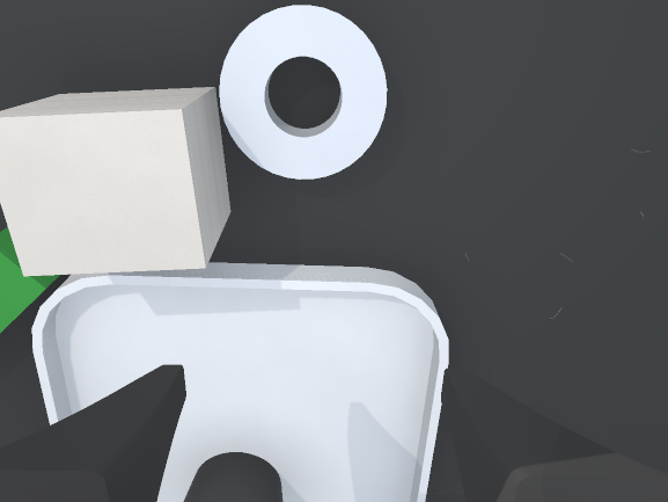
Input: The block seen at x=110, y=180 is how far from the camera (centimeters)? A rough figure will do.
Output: Estimated at 18 centimetres.
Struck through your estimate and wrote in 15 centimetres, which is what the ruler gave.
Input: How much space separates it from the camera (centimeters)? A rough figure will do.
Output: 15 centimetres from the camera.
